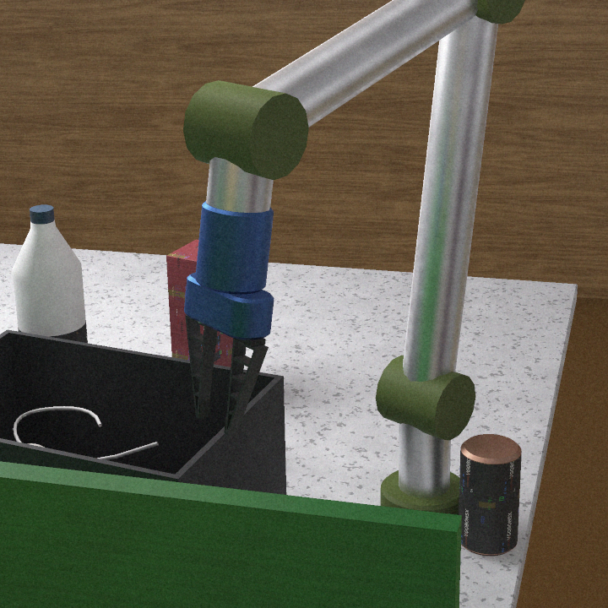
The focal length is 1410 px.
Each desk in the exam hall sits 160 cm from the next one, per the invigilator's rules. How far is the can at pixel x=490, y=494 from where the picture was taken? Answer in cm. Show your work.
Real size ≈ 13.3 cm
Opposite edges: (487, 555), (491, 434)
Size in pixels = √((491 − 487)² + (555 − 434)²) = 121 px
Distance = focal length × real size / size in pixels = 1410 × 13.3 / 121 = 155.0 cm
